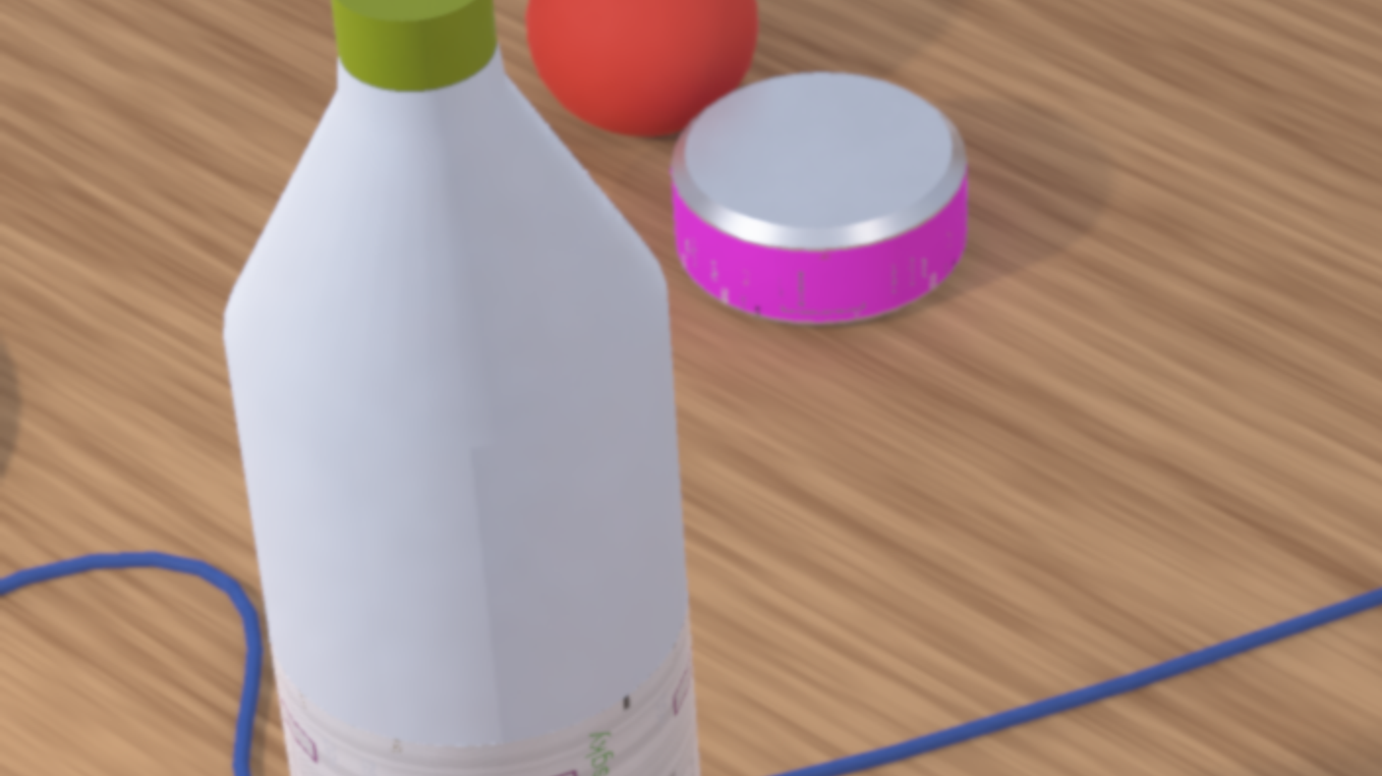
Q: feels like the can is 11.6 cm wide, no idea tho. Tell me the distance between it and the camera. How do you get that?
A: Real size ≈ 8.3 cm
Opposite edges: (675, 199), (966, 199)
Size in the image = 966 - 675 = 291 px
Focal length ≈ 4260 px
Distance from the camera = focal length × real size / size in the image = 4260 × 8.3 / 291 = 121.5 cm
